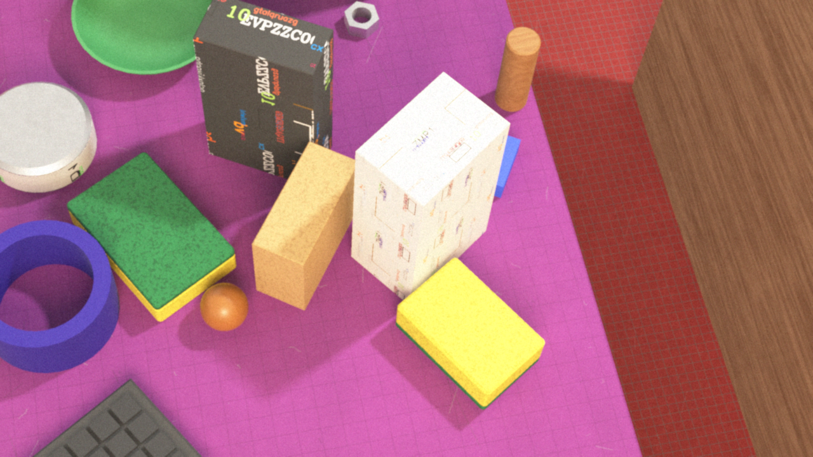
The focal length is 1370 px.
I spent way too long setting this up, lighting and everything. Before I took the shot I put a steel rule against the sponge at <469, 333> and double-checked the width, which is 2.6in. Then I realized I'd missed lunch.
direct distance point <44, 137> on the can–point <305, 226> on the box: 8.8in.
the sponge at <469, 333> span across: 2.6in.
